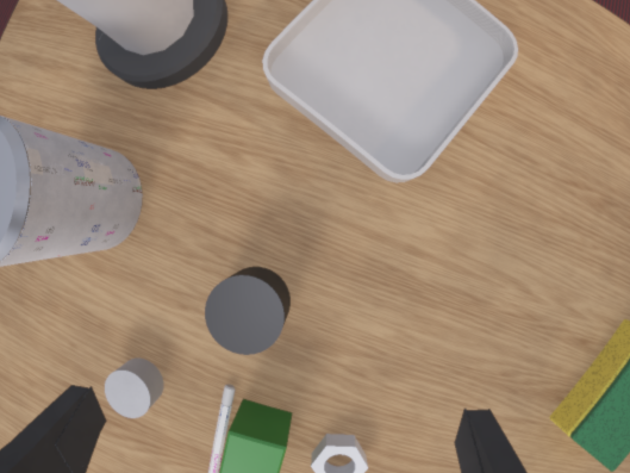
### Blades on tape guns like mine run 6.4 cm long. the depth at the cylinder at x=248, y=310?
Roughly 21.7 cm.

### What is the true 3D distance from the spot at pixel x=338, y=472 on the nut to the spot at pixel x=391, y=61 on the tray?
I get 27 cm.

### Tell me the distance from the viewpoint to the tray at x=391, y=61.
Somewhere near 24.9 cm.

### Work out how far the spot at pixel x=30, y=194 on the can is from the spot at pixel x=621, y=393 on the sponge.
Looks like 34.6 cm.

